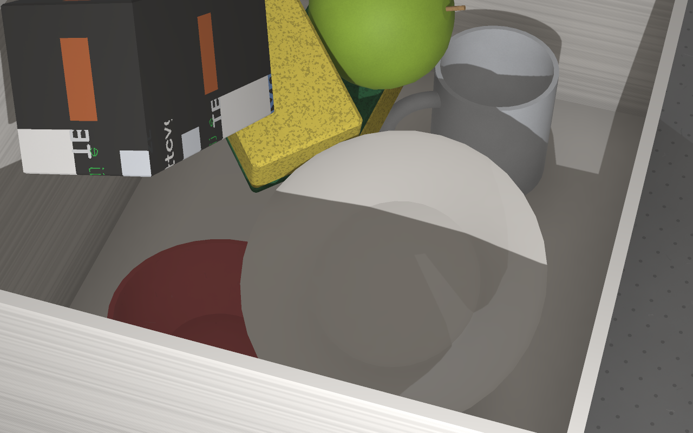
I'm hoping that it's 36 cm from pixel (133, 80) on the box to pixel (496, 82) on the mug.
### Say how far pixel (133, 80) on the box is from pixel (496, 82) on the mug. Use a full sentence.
The straight-line distance between pixel (133, 80) on the box and pixel (496, 82) on the mug is 33.9 cm.

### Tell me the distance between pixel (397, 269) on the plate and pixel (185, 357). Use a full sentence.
The straight-line distance between pixel (397, 269) on the plate and pixel (185, 357) is 20.6 cm.

